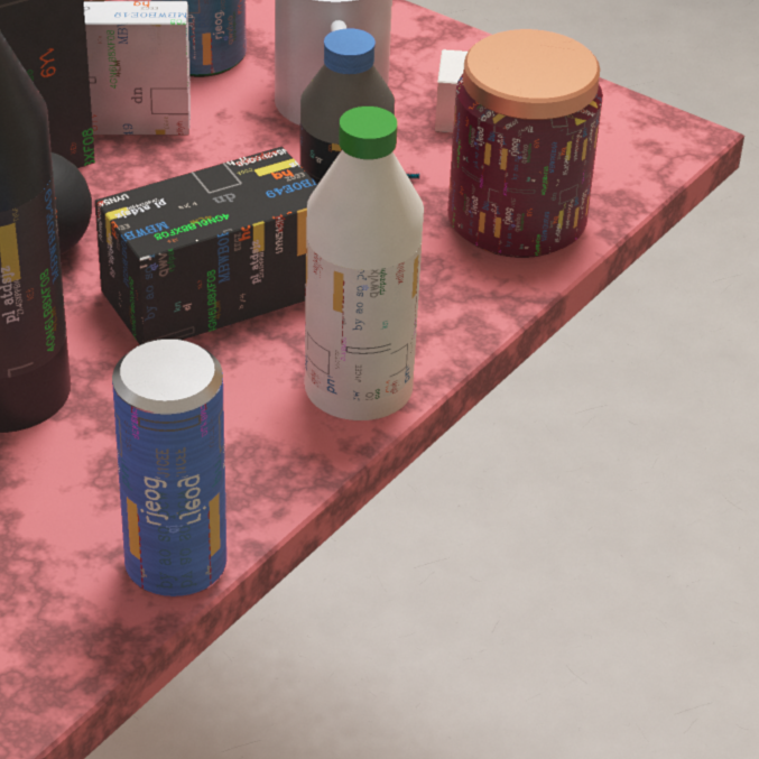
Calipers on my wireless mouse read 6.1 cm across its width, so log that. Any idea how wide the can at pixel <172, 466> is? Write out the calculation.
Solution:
Depth ≈ 98.7 cm
Endpoints: (118, 470), (224, 466)
Apparent size = sqrt((224 - 118)^2 + (470 - 466)^2) = 106 px
Focal length ≈ 2020 px
Physical size = depth * apparent size / focal length = 98.7 * 106 / 2020 = 5.2 cm
